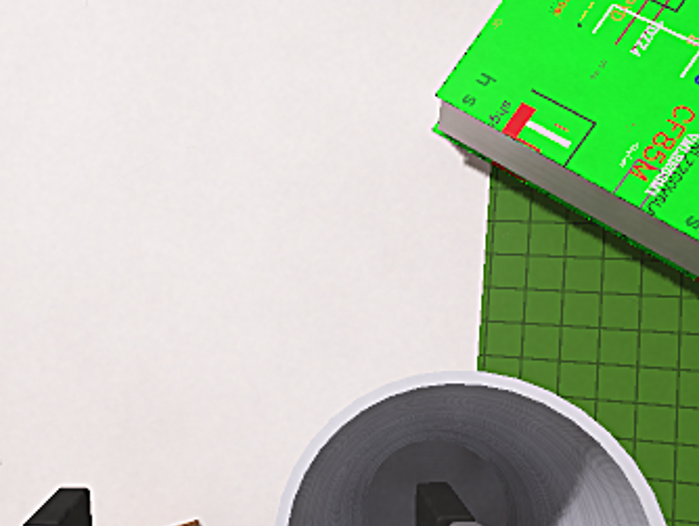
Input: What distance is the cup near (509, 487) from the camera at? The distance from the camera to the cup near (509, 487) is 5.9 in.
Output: The stated value is 5.9 in.
